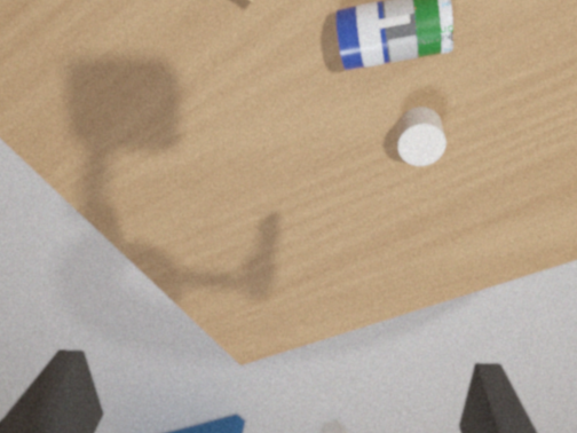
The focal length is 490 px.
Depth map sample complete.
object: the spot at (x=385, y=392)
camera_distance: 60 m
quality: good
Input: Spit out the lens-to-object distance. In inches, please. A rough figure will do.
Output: I think there's been a mix-up: it looks like 60 in, not 60 m.
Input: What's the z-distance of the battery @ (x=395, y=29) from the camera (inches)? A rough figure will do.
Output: Approx. 10 in.
